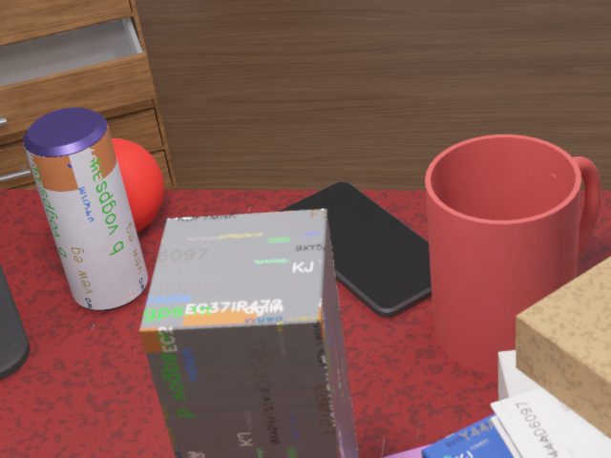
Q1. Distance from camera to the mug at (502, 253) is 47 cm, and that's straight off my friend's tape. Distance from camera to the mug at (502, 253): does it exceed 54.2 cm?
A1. no

